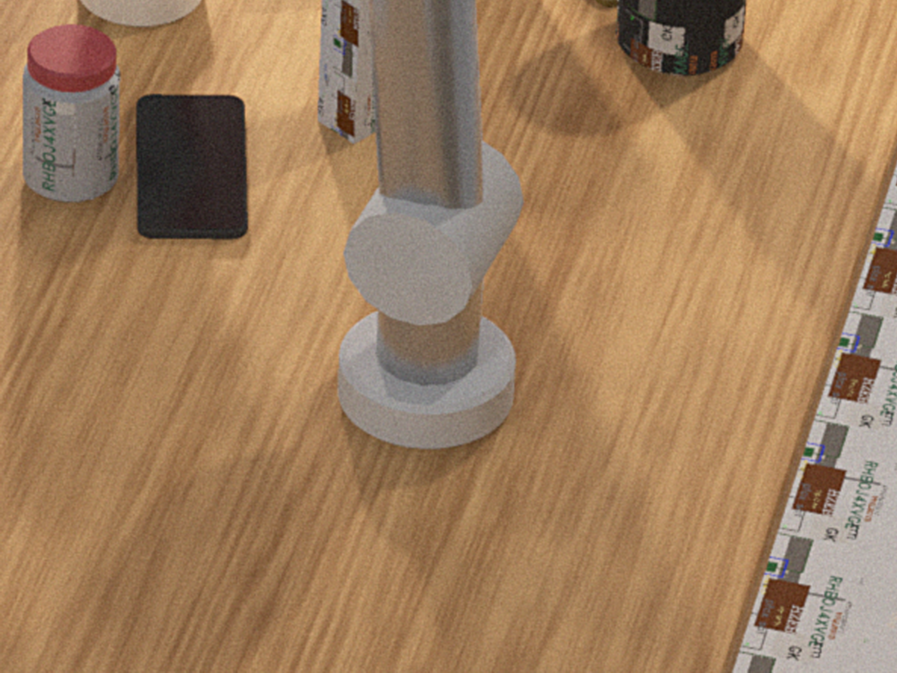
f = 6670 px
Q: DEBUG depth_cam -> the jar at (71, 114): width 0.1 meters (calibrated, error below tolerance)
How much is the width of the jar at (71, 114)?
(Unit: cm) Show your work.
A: Real size = 10.0 cm (given)
Answer: 10.0 cm
